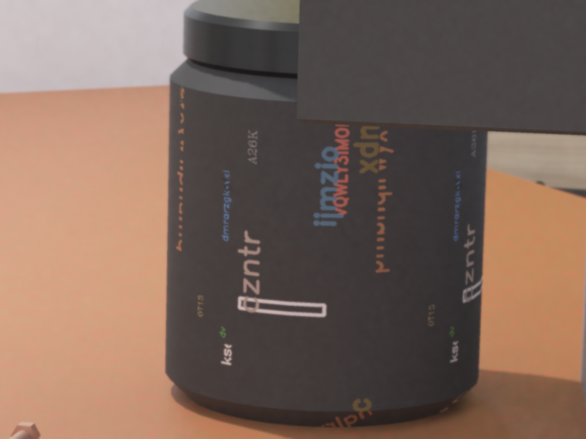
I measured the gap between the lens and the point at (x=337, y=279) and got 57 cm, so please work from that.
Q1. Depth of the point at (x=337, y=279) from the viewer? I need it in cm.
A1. 57 cm

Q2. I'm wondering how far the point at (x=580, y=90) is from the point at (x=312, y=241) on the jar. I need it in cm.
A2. Approximately 15.2 cm

